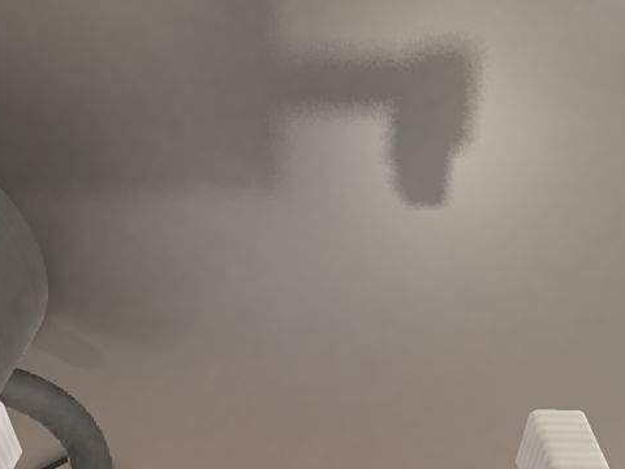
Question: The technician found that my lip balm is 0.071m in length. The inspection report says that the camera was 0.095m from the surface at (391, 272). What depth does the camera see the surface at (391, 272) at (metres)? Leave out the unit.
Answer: 0.095

